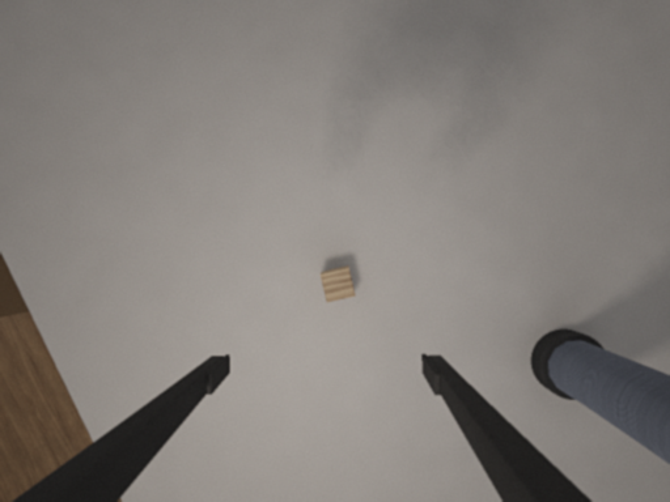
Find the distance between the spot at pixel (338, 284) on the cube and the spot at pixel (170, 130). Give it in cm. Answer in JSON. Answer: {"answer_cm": 32.8}
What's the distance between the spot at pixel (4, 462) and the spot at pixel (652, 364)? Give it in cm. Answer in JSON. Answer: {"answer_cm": 230.7}
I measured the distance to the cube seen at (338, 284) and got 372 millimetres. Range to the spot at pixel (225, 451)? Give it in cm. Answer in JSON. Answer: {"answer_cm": 42.1}
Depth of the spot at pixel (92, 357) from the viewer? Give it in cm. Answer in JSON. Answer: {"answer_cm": 42.8}
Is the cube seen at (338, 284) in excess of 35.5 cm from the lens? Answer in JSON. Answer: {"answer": true}
